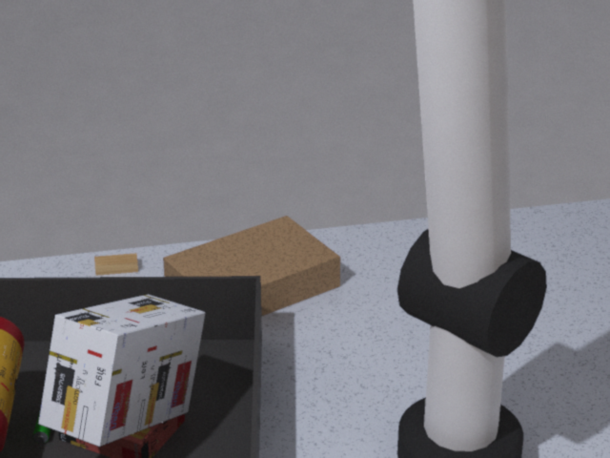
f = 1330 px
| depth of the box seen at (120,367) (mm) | 1045 |
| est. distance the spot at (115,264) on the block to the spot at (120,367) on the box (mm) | 375 |
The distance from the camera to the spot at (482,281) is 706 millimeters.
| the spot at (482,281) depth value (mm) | 706 |
